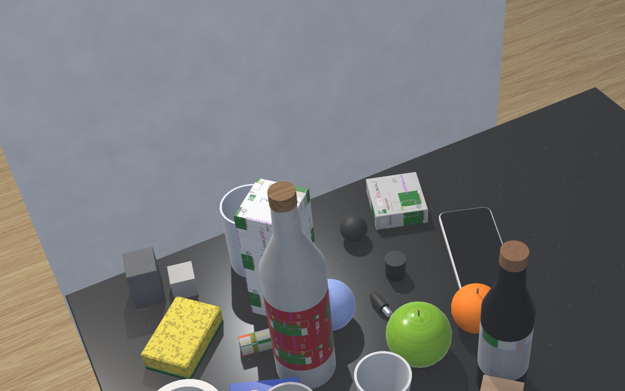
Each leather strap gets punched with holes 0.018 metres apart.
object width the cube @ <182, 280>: 0.035 metres.
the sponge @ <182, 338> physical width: 0.072 metres.
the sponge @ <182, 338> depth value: 1.154 metres.
